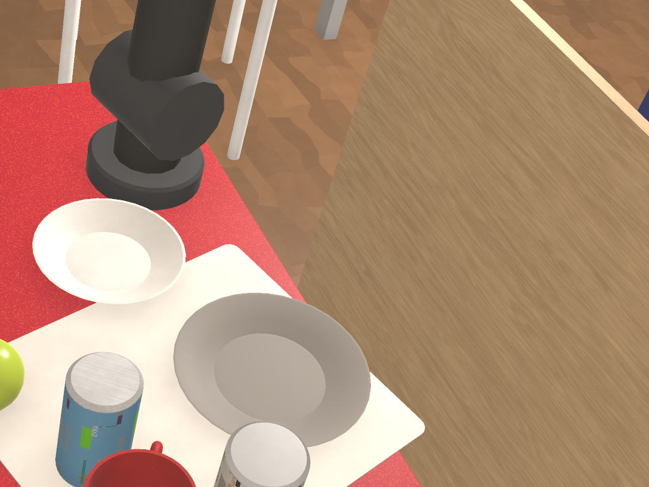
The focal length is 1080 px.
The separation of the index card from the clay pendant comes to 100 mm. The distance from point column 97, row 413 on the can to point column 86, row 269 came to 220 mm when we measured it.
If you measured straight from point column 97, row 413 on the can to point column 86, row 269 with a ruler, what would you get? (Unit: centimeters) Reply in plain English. The answer is 22 centimetres.
